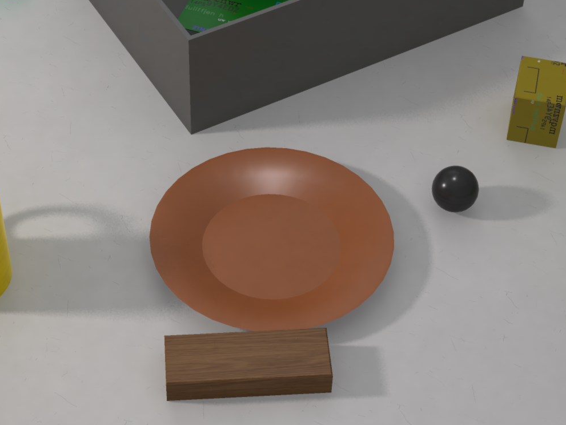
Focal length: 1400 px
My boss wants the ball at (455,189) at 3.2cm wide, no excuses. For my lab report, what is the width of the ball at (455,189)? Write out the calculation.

Distance from the camera ~ 127.1 cm
Opposite edges: (432, 188), (478, 188)
Apparent span = 478 - 432 = 46 px
Real span = distance from the camera * apparent span / focal length = 127.1 * 46 / 1400 = 4.2 cm
